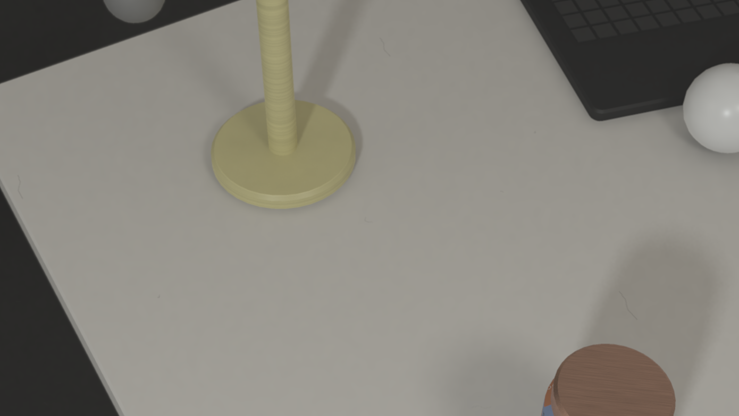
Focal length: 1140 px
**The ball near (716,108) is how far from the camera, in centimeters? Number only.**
82.3

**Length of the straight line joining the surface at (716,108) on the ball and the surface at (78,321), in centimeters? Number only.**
47.3

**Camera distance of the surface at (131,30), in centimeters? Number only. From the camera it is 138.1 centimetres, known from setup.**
138.1

